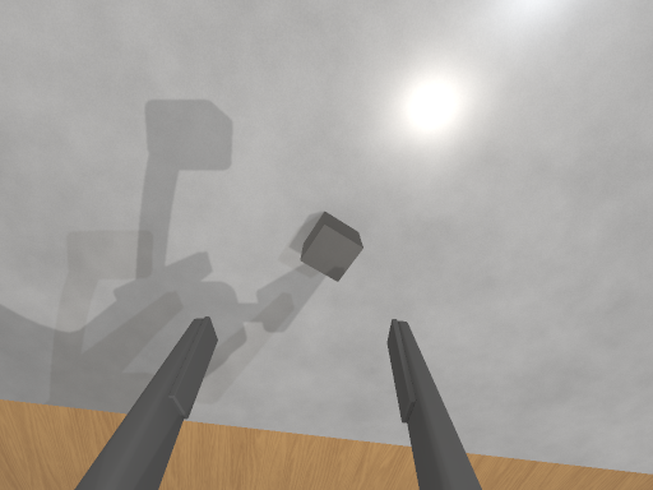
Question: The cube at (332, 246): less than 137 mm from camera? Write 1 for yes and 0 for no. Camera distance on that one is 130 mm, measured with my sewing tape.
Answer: 1

